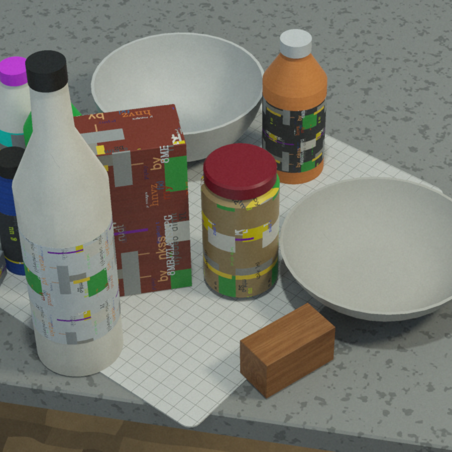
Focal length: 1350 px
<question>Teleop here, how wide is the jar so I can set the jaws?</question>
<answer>~7 cm</answer>
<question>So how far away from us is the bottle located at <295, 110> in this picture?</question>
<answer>~129 cm</answer>
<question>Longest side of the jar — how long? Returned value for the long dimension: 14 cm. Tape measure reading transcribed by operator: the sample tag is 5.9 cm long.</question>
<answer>14 cm</answer>
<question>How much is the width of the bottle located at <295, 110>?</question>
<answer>~6 cm</answer>
